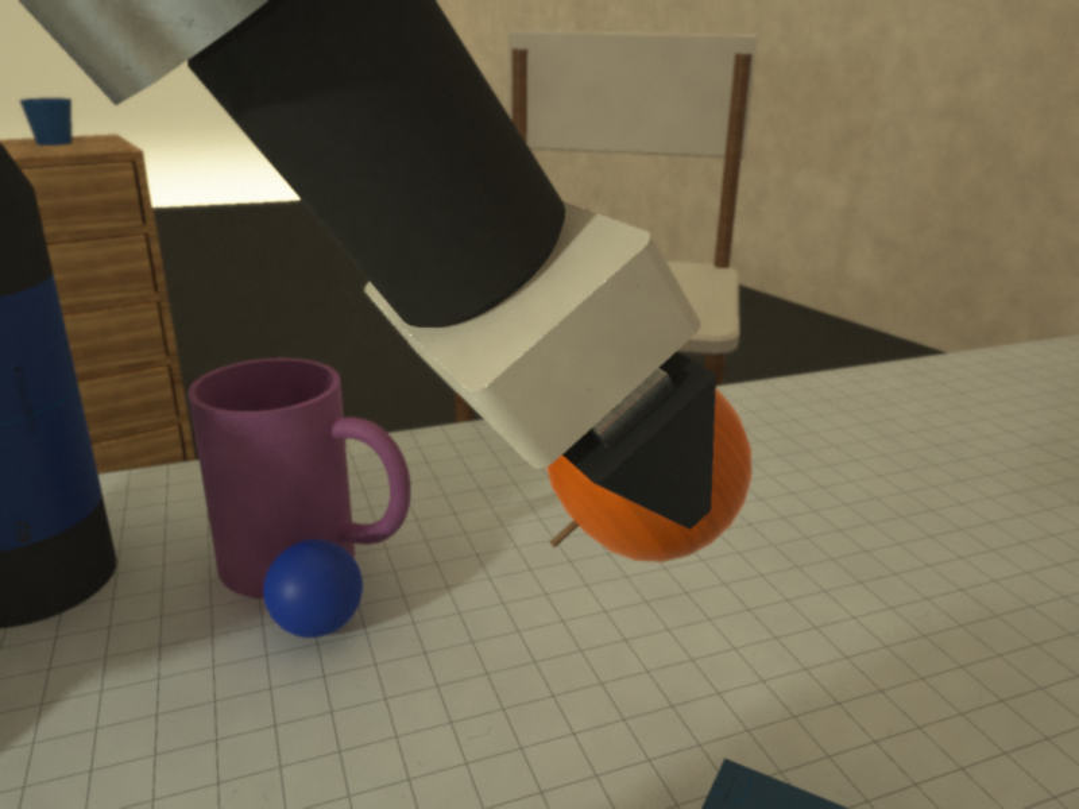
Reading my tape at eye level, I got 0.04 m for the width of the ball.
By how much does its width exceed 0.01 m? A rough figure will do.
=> Going by the figure you gave, it's 0.03 m.
